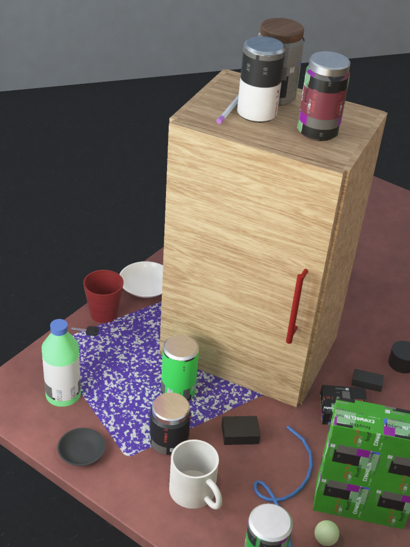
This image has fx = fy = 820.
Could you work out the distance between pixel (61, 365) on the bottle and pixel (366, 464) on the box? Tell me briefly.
Straight line: 55 cm.
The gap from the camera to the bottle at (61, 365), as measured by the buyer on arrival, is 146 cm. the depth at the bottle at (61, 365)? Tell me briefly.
The depth is 146 cm.
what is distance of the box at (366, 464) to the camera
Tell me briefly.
The camera is 129 cm from the box at (366, 464).
